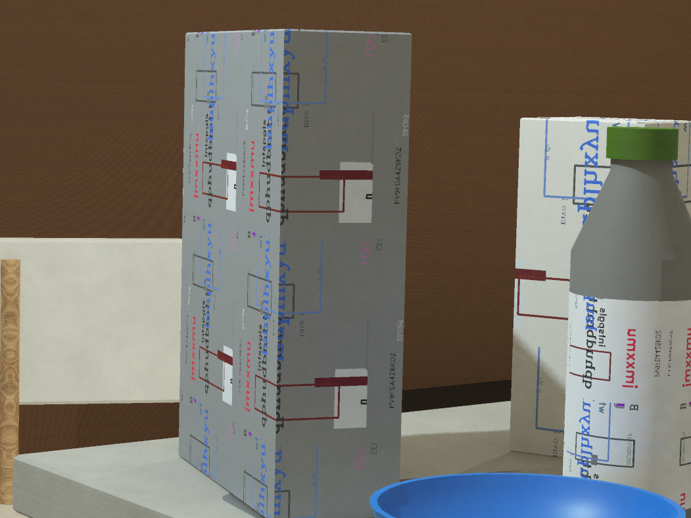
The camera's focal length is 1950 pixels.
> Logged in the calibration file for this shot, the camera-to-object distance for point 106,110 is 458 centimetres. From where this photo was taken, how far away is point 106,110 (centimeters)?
458 centimetres
